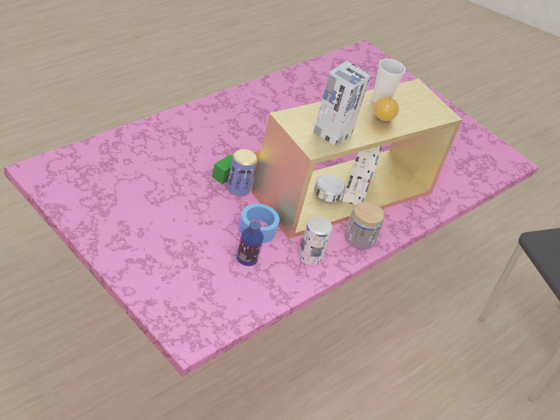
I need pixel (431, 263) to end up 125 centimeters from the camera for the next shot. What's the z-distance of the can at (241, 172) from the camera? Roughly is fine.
242 centimeters

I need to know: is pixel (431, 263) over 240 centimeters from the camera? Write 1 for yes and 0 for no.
1

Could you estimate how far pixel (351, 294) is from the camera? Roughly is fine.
350 centimeters

